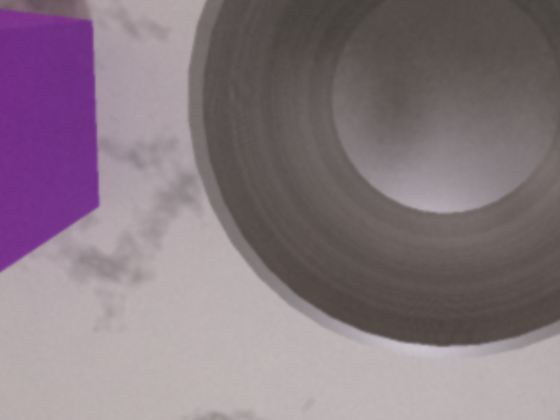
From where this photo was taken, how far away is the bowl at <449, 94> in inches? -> 6.7
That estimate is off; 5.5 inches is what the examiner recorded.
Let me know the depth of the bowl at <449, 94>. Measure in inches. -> 5.5
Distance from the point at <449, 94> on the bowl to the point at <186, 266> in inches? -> 2.7
